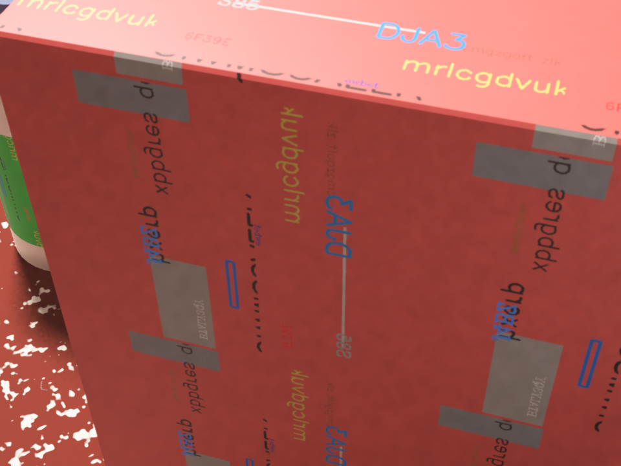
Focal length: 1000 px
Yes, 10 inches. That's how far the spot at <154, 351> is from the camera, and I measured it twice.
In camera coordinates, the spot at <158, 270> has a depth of 9 inches.
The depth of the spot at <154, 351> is 10 inches.
